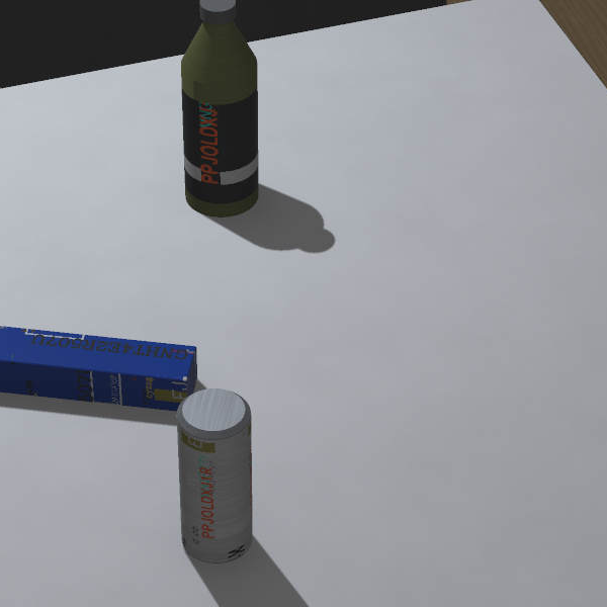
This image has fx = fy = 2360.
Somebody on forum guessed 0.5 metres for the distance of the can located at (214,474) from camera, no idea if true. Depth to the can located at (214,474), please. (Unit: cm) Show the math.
Real span ~ 5.2 cm
Edges: (180, 476), (251, 475)
Span in the image = sqrt((251 - 180)**2 + (476 - 475)**2) = 71 px
Distance from the camera = focal length * real span / span in the image = 2360 * 5.2 / 71 = 172.8 cm
